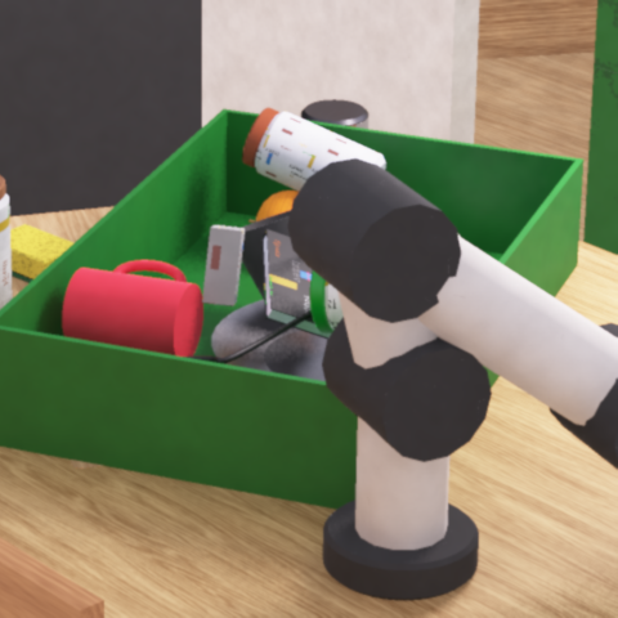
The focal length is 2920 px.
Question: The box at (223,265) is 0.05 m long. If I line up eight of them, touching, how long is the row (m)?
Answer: That would be 0.4 m.

